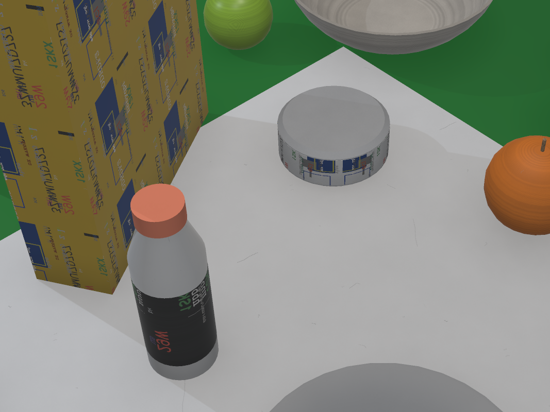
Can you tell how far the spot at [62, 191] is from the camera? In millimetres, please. 620 mm.
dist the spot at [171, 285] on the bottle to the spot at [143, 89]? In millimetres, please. 163 mm.
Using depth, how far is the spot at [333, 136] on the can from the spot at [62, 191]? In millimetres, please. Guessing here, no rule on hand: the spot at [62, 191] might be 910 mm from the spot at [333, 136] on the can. 215 mm.
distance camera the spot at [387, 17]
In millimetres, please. 894 mm.
